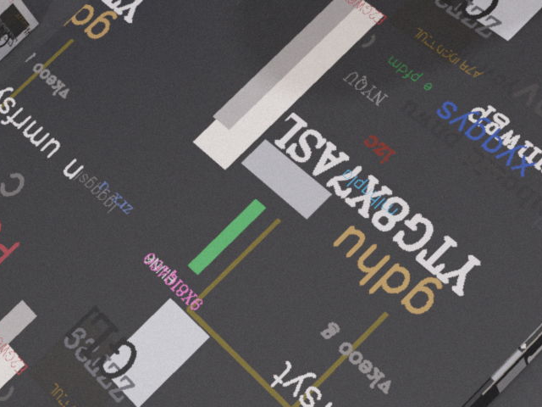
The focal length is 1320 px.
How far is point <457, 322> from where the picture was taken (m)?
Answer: Approx. 0.302 m.
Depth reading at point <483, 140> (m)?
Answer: Approx. 0.321 m.
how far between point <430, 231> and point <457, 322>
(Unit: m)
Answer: Approx. 0.025 m.
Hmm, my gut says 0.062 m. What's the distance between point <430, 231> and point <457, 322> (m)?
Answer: Approx. 0.025 m.
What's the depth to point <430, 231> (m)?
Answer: Approx. 0.314 m.
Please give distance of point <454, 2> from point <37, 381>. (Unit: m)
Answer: Approx. 0.144 m.
